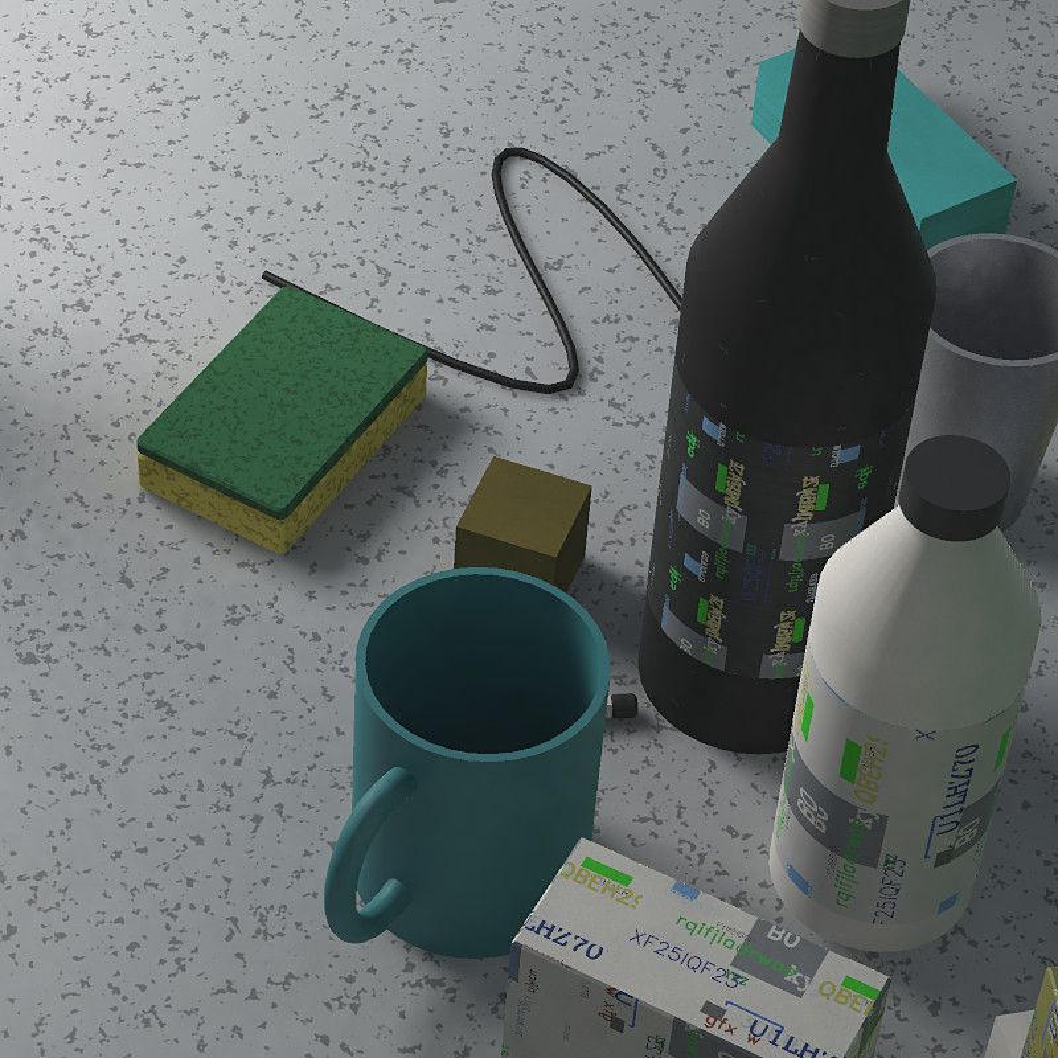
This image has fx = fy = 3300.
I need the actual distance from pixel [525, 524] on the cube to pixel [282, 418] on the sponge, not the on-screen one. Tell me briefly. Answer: It comes to 106 millimeters.
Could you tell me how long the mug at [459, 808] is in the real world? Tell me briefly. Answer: Somewhere around 127 millimeters.
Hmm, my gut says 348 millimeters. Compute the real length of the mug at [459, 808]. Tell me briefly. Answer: Roughly 127 millimeters.
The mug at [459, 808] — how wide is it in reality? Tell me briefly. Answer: Looks like 76 millimeters.
